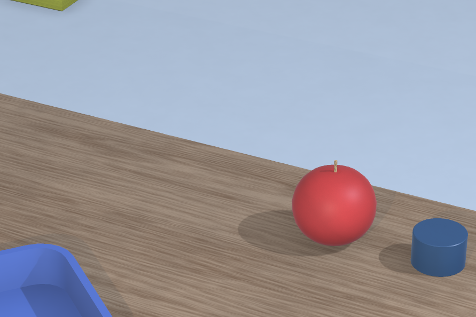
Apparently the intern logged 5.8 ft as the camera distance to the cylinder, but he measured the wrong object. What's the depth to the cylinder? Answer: 4.4 ft
